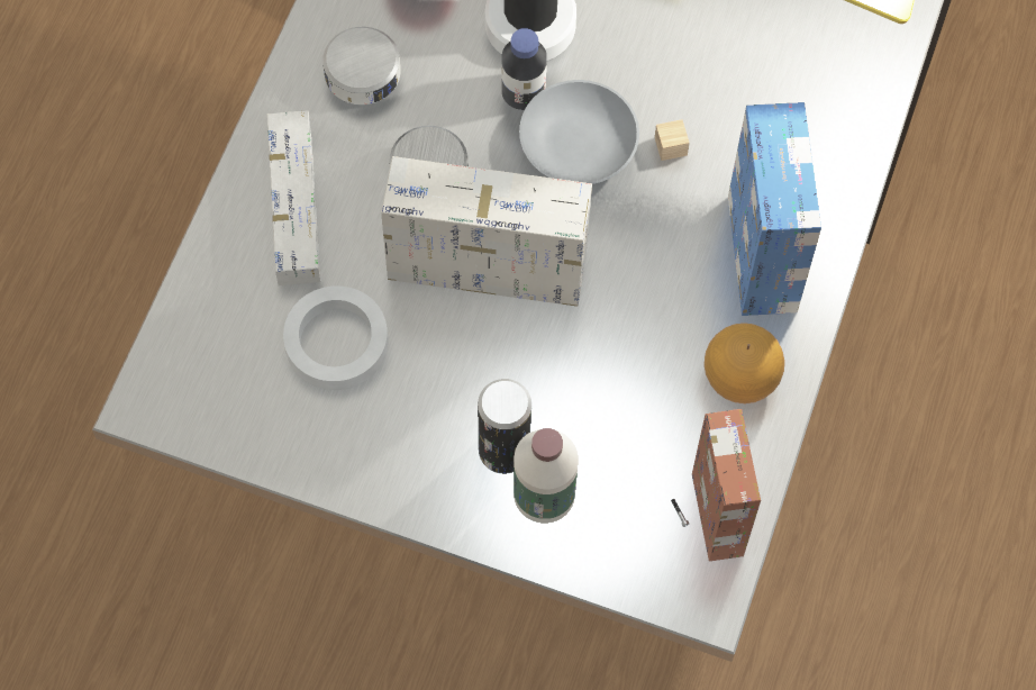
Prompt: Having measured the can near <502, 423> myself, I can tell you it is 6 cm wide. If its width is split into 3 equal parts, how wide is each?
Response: 2 cm

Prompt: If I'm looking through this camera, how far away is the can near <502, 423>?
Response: approx. 258 cm

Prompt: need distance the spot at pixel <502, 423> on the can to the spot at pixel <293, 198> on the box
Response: approx. 44 cm

